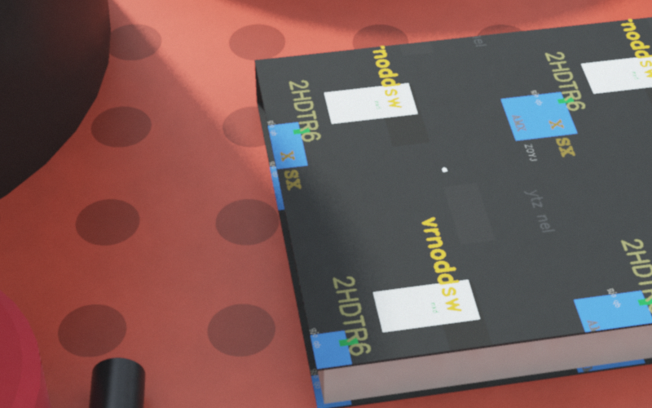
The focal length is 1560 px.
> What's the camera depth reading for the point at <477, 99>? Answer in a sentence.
It's 47.9 cm away.
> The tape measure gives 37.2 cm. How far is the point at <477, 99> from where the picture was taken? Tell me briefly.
Based on your figure, 37.2 cm.
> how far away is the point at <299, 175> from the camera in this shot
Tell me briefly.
35.4 cm.
